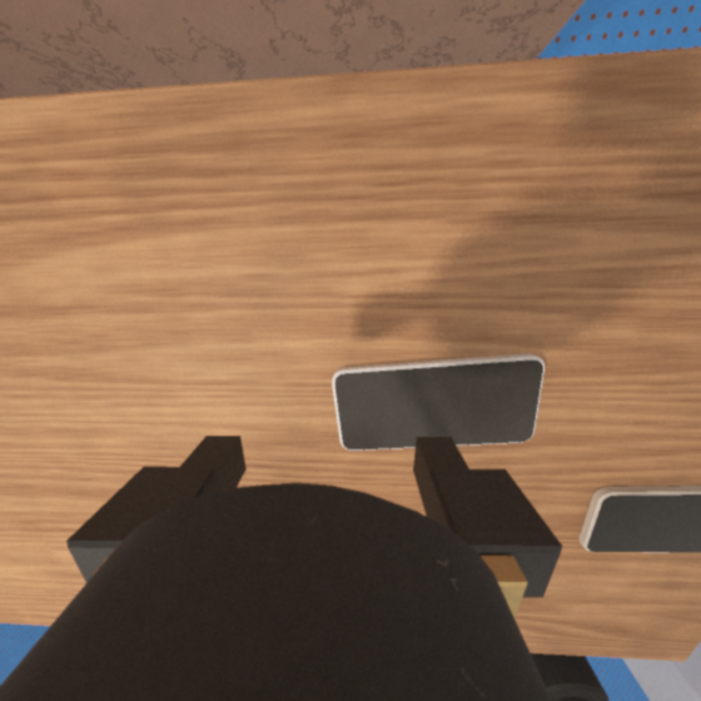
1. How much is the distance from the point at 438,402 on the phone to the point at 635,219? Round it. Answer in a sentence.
Going straight from the point at 438,402 on the phone to the point at 635,219 covers 6 in.
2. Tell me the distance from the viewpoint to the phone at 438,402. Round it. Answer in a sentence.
The camera is separated from the phone at 438,402 by 7 in.
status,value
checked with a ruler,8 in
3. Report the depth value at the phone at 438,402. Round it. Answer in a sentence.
The z-distance from the camera to the phone at 438,402 is 8 in.
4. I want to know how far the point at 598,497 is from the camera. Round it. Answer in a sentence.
The camera sees the point at 598,497 at a depth of 9 in.
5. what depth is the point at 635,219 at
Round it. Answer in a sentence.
The distance from the camera to the point at 635,219 is 6 in.
